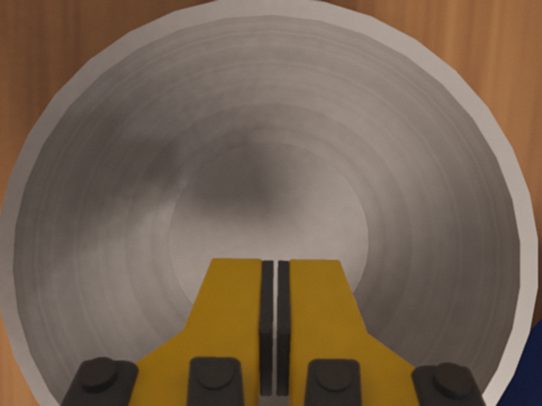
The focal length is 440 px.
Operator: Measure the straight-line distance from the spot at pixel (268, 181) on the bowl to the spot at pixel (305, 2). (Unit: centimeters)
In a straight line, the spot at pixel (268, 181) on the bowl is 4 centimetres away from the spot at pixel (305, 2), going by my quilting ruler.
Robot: 4
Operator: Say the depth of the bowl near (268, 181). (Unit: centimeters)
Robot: 10
